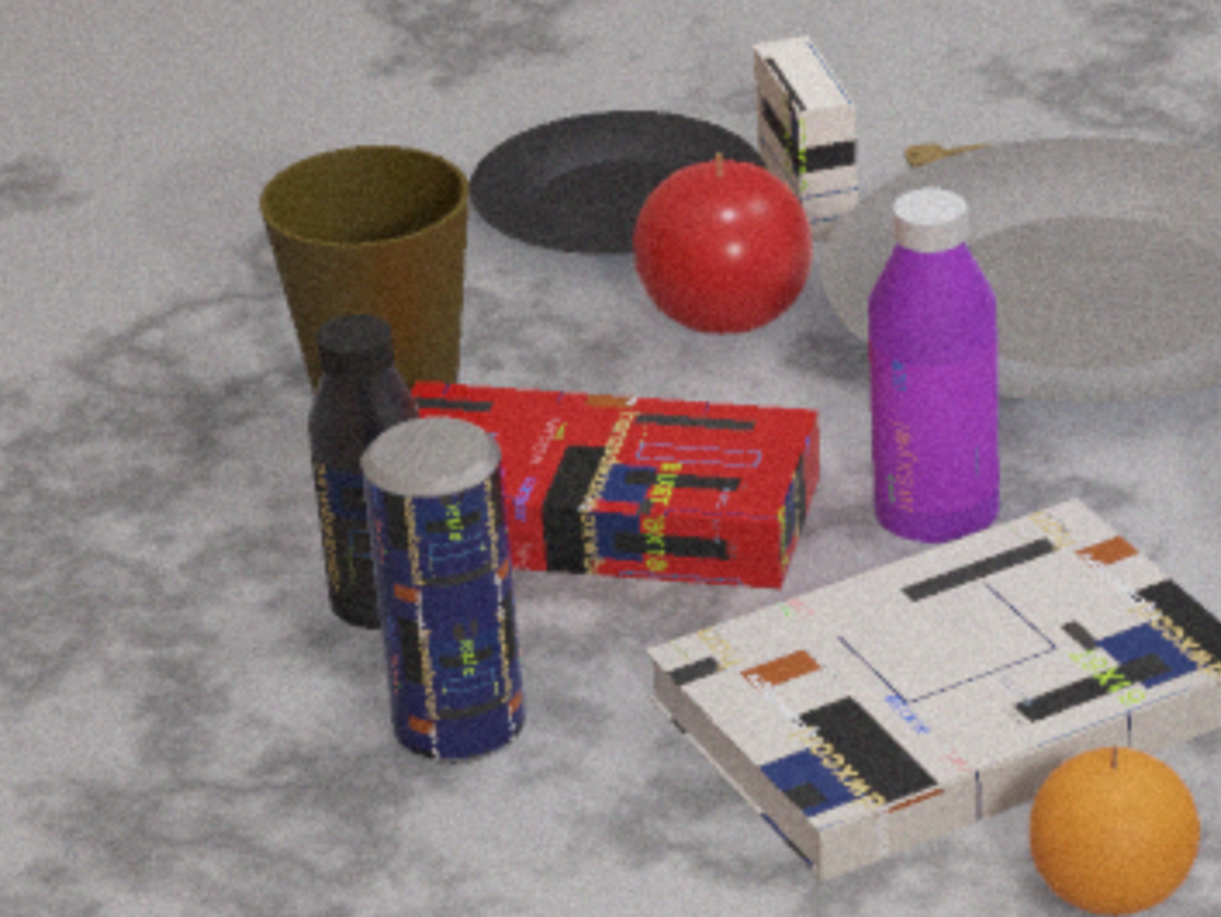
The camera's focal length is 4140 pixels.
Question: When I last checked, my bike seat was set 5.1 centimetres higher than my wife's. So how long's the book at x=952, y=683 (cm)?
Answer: 21

